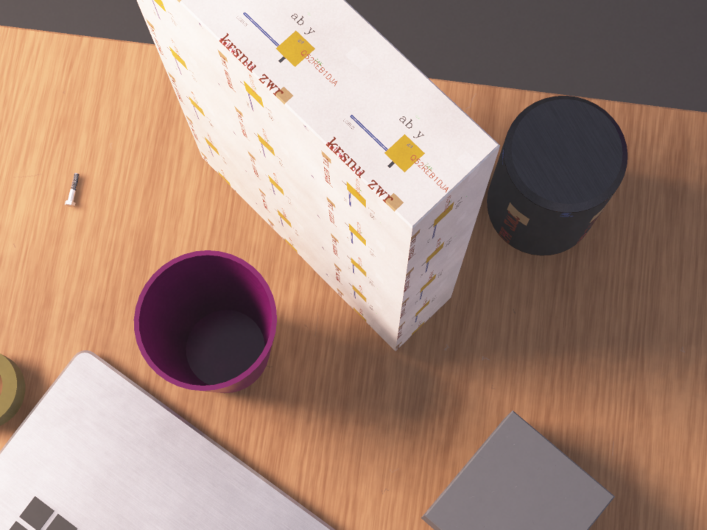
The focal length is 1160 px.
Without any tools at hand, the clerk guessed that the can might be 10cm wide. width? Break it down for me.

Depth ≈ 69.0 cm
Endpoints: (504, 142), (603, 208)
Apparent size = √((603 − 504)² + (208 − 142)²) = 119 px
Physical size = depth × apparent size ÷ focal length = 69.0 × 119 ÷ 1160 = 7.1 cm
